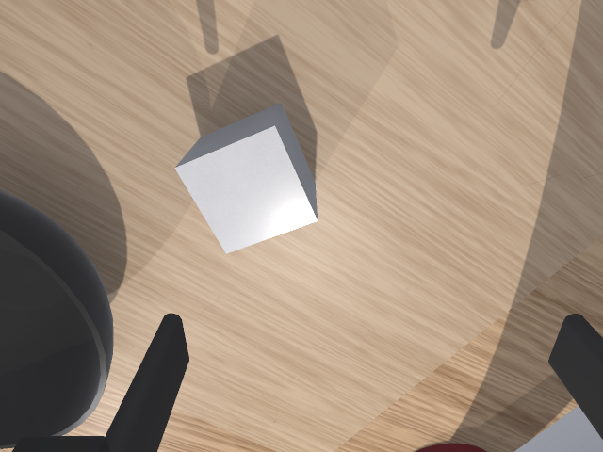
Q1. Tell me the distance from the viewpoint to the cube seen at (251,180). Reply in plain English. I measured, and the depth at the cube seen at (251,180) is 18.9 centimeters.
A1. The range from the camera to the cube seen at (251,180) is 18.9 centimeters.

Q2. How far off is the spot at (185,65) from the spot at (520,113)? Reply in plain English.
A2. A string stretched from the spot at (520,113) to the spot at (185,65) would measure 19.1 centimeters.

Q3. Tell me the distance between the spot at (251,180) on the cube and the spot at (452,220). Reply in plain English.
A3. The spot at (251,180) on the cube and the spot at (452,220) are 14.3 centimeters apart.

